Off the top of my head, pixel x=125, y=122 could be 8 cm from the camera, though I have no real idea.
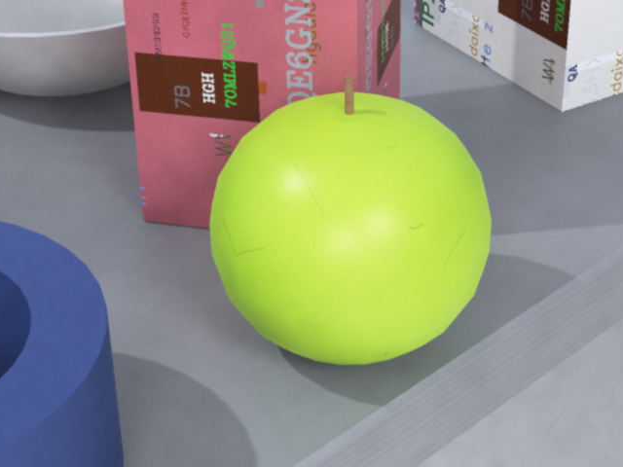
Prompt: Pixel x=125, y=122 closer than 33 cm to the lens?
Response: No.

